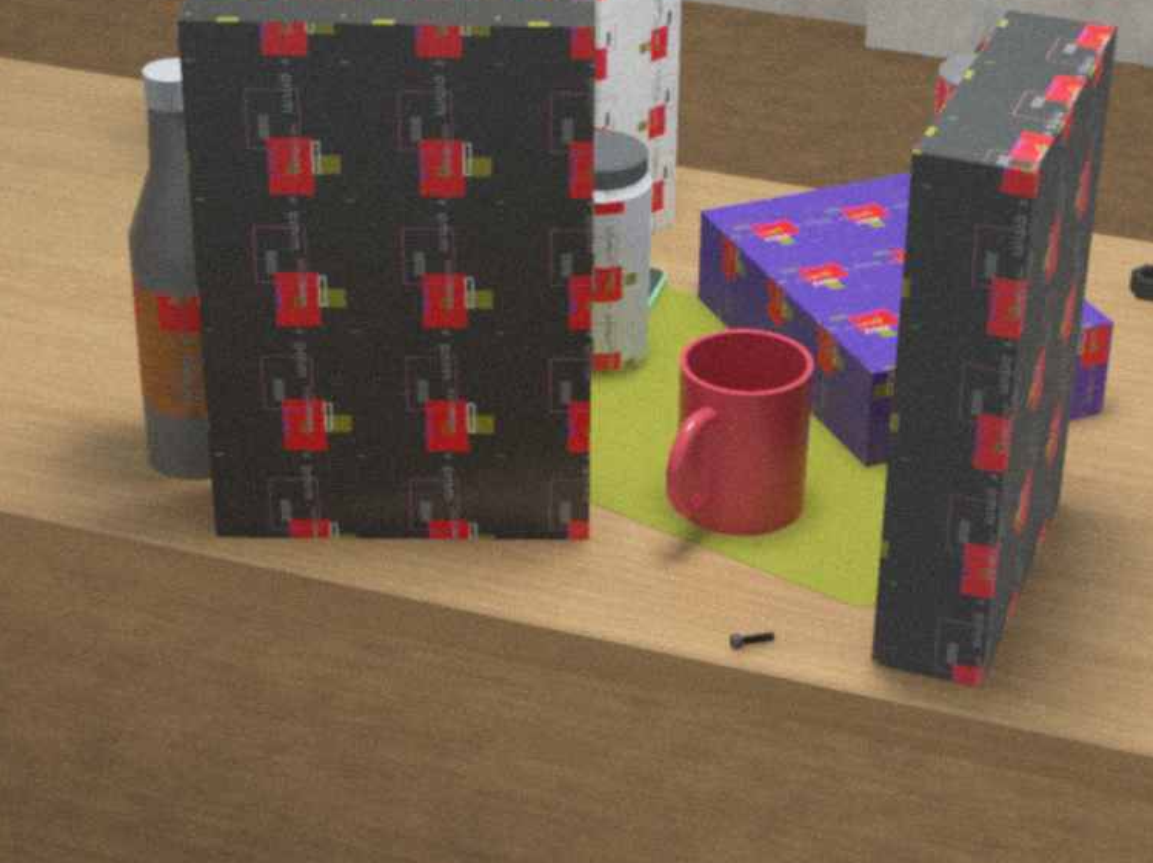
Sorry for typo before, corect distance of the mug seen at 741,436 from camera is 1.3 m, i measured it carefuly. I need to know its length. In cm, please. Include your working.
Distance = 130.0 cm (from the question)
Endpoints: (731, 534), (746, 330)
Span in pixels = sqrt((746 - 731)^2 + (534 - 330)^2) = 205 px
Focal length: about 2500 px
True span = distance * span in pixels / focal length = 130.0 * 205 / 2500 = 10.7 cm
